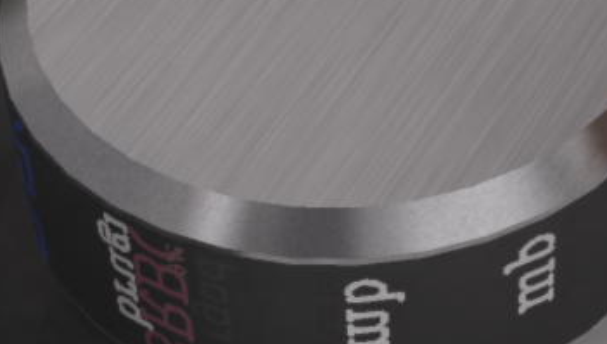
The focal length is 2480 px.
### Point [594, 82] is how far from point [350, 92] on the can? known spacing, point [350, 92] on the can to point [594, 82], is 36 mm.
36 mm

